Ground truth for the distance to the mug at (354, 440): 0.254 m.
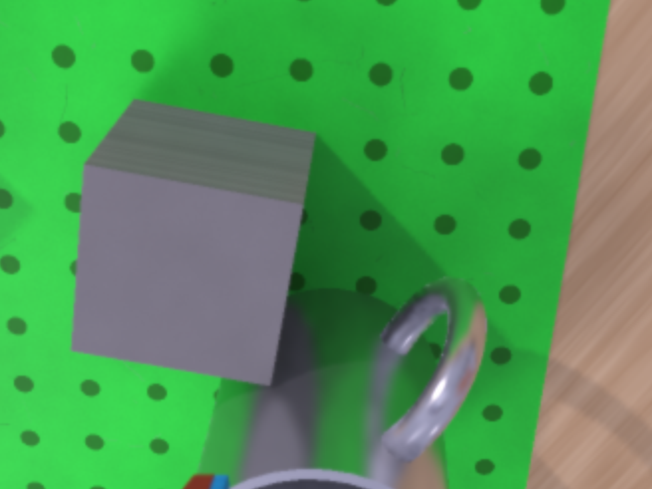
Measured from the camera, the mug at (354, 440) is 0.254 m away.
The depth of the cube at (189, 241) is 0.259 m.
